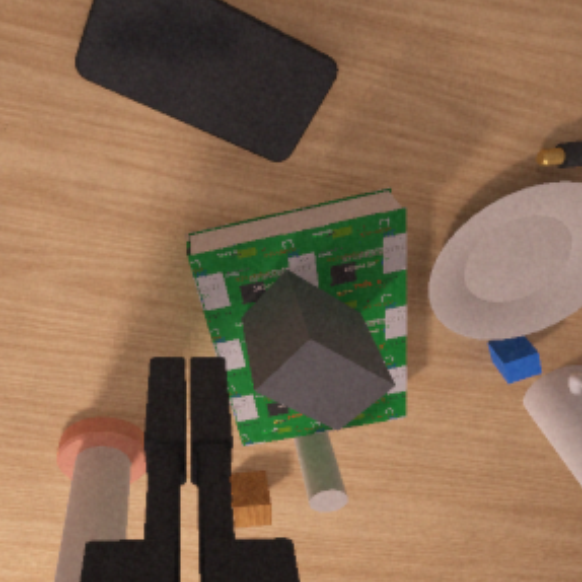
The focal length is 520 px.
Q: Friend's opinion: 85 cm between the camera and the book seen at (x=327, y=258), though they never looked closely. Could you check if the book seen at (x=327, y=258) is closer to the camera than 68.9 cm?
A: Yes.
